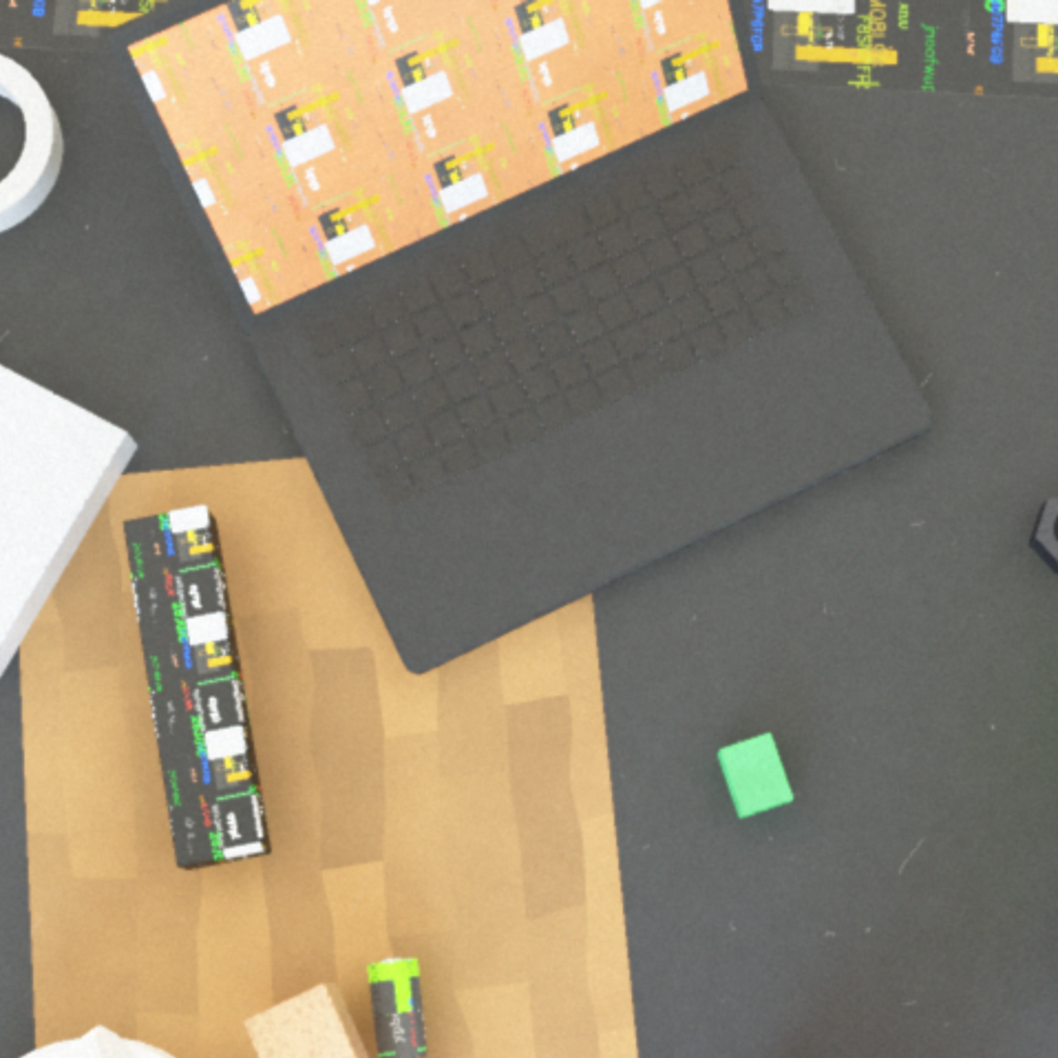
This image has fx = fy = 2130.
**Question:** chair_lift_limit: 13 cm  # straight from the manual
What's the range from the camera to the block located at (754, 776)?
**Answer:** 112.4 cm

